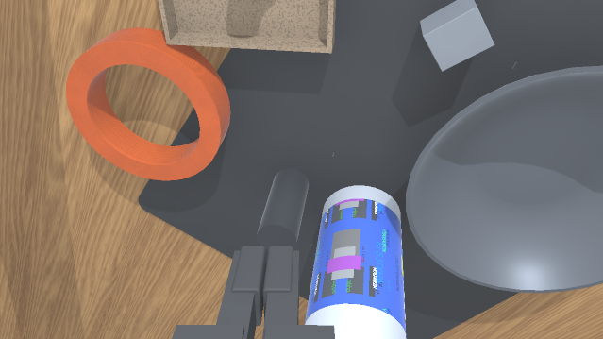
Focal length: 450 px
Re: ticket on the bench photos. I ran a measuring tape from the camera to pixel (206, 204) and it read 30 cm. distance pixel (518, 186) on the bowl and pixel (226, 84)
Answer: approx. 17.3 cm
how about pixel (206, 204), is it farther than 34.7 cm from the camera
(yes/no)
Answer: no
